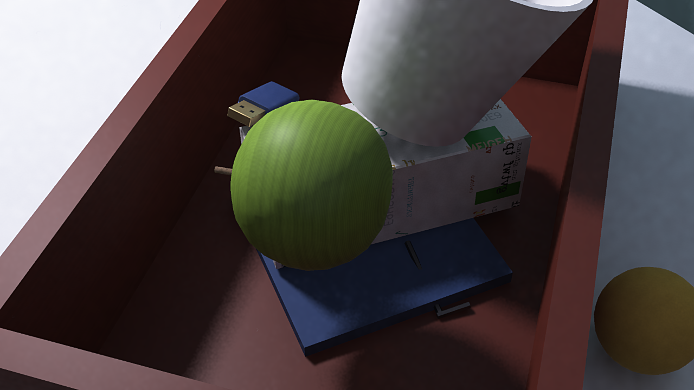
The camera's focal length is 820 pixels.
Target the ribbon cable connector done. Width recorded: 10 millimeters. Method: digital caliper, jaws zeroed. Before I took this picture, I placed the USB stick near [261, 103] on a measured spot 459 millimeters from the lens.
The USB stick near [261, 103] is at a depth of 459 millimeters.
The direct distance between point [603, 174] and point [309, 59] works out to 279 millimeters.
